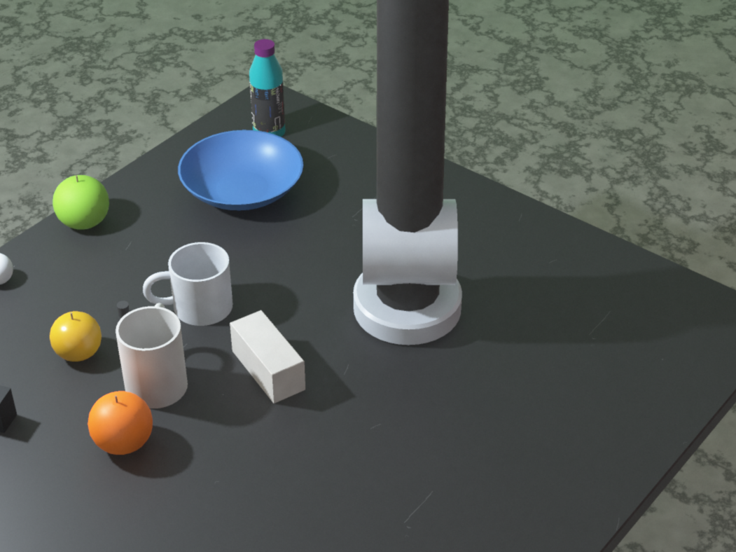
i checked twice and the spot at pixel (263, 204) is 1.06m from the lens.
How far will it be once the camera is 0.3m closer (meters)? 0.76m
